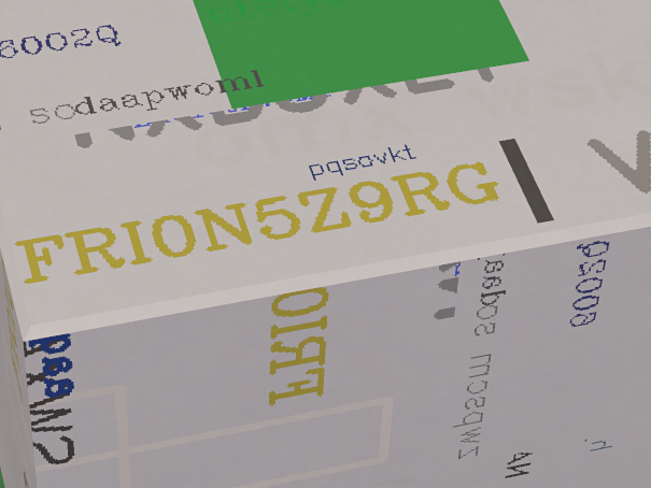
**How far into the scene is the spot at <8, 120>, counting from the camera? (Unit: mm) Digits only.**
188

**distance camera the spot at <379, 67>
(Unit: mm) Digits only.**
195

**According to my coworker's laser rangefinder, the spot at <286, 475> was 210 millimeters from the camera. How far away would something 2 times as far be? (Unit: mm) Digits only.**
420

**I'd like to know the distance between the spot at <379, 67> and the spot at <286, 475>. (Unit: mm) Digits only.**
40

